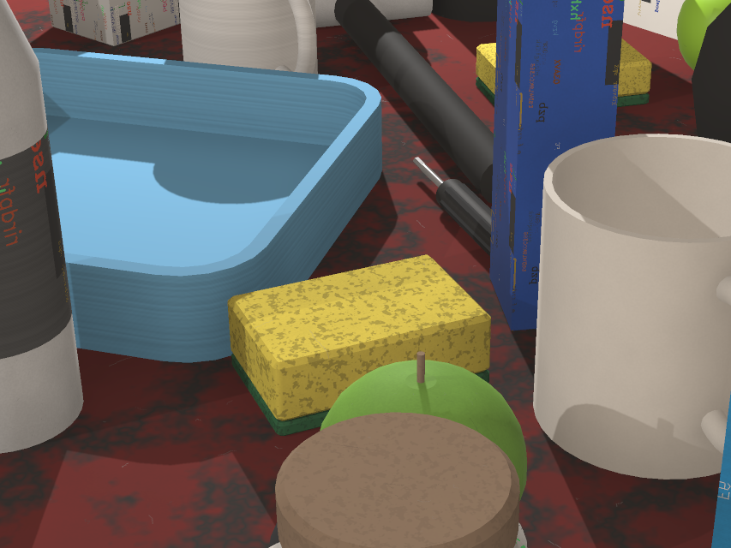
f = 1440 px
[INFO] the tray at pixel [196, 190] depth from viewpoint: 72.2 centimetres
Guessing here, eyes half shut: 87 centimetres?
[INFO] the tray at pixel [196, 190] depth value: 72.2 centimetres
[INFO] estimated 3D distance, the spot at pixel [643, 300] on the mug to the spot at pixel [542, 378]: 6.5 centimetres
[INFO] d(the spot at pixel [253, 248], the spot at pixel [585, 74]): 15 centimetres
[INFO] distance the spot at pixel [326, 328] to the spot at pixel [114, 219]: 19 centimetres
